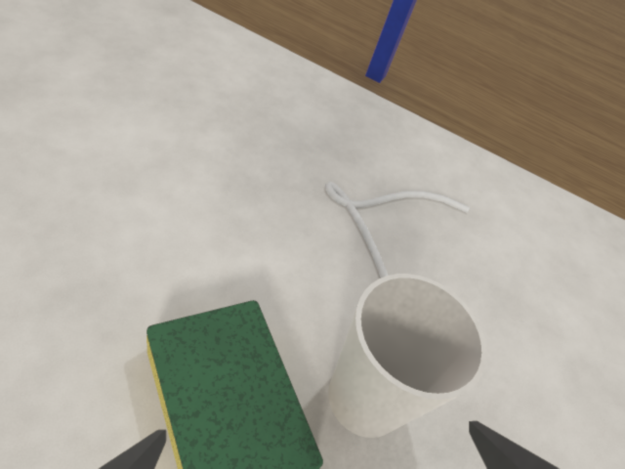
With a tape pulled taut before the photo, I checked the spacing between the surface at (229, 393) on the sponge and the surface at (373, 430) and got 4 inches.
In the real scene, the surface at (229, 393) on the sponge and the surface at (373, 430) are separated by 4 inches, point to point.
